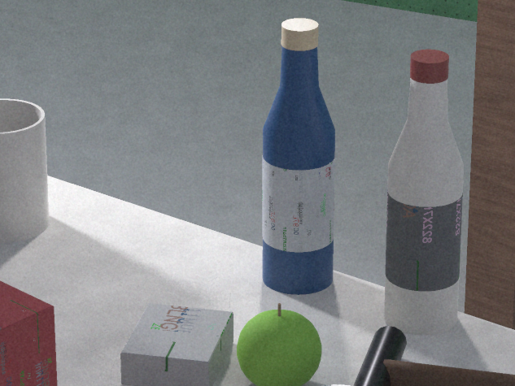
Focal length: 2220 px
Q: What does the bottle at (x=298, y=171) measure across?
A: 0.06 m
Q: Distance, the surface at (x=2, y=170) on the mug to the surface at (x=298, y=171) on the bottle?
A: 0.28 m
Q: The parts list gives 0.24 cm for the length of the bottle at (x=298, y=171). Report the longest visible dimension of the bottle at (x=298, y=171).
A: 0.24 cm can't be right. It looks like about 0.24 m.
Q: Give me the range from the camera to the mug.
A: 1.93 m
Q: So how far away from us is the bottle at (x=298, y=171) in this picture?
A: 1.82 m
